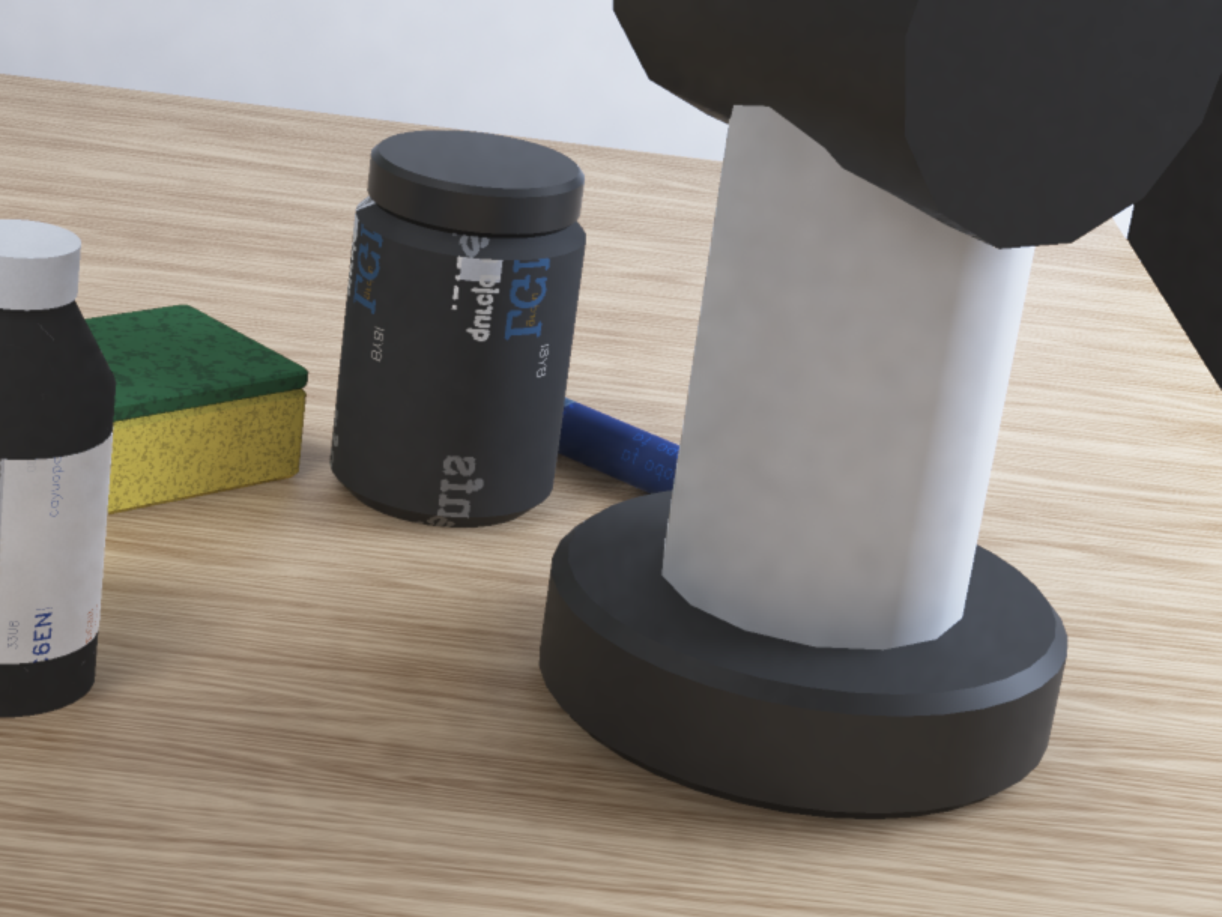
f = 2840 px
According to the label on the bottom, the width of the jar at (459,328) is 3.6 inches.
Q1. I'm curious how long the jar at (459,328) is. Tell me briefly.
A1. 6.3 inches end to end.

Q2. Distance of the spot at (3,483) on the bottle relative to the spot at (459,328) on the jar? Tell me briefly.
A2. Straight line: 9.7 inches.

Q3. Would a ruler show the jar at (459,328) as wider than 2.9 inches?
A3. yes

